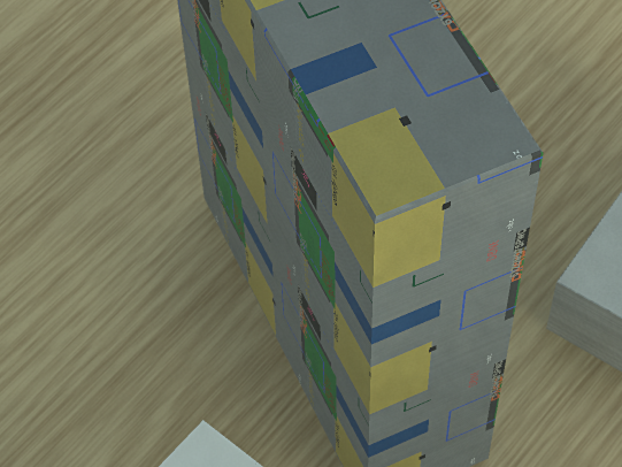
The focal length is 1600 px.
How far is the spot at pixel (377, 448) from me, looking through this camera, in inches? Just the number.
22.3
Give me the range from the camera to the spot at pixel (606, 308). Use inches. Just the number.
24.2
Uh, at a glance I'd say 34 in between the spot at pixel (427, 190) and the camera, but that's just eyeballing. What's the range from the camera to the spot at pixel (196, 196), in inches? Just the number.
27.2
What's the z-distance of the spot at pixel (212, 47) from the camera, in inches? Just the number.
21.8
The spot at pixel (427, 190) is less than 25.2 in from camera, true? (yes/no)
yes
